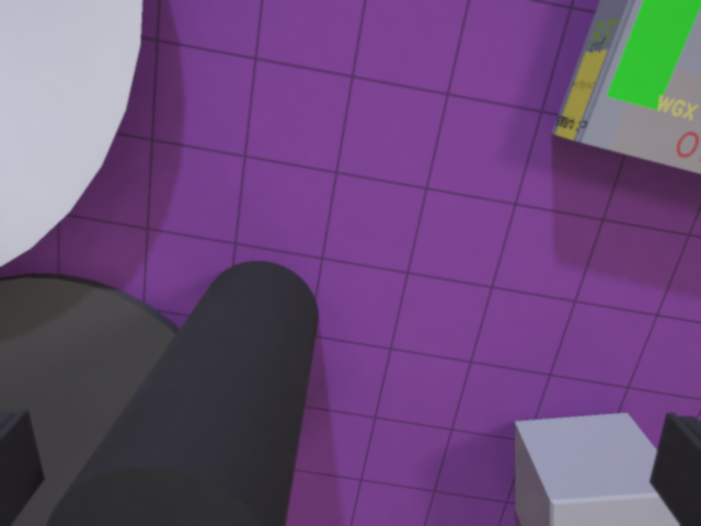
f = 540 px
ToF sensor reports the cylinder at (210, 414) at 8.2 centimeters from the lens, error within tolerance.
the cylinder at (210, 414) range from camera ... 8.2 centimeters
